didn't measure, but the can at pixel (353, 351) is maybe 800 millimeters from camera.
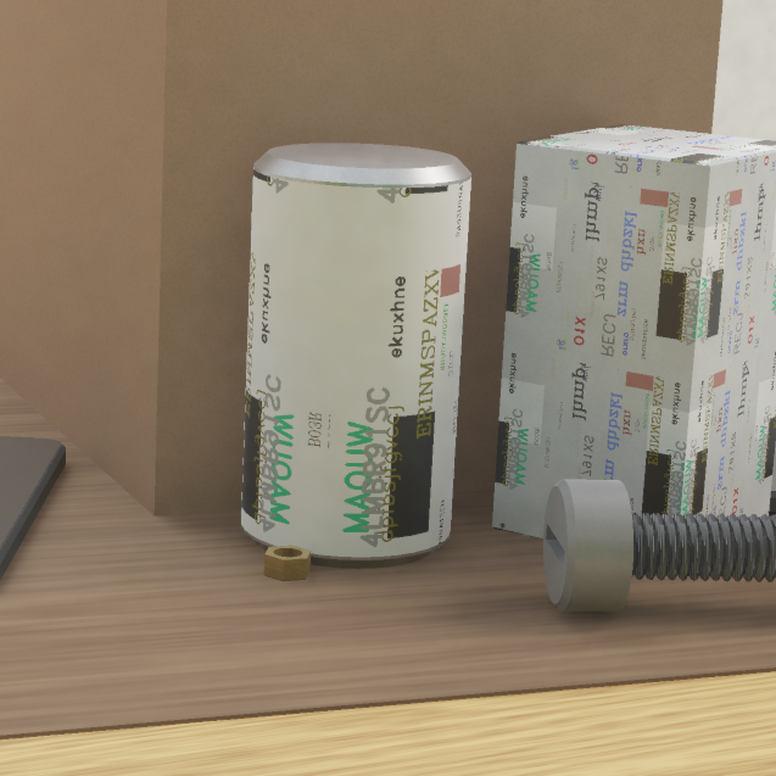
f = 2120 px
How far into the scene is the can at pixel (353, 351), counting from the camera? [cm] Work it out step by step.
Physical size ≈ 6.4 cm
Edge pixels: (247, 350), (459, 361)
Size in pixels = √((459 − 247)² + (361 − 350)²) = 212 px
Distance from the camera = focal length × physical size ÷ size in pixels = 2120 × 6.4 ÷ 212 = 64.0 cm
